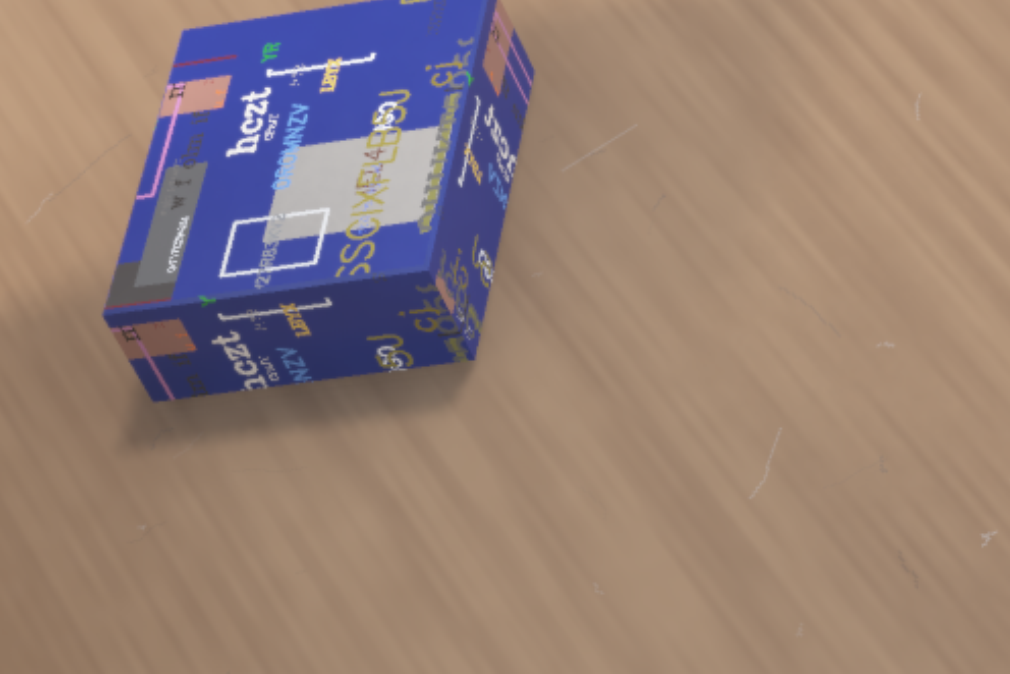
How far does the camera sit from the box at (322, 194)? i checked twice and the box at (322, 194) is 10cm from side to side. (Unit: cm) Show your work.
Actual size ≈ 10.0 cm (given)
Edge pixels: (130, 217), (514, 166)
Apparent size = √((514 − 130)² + (217 − 166)²) = 387 px
Focal length ≈ 4980 px
Depth = focal length × actual size / apparent size = 4980 × 10.0 / 387 = 128.7 cm
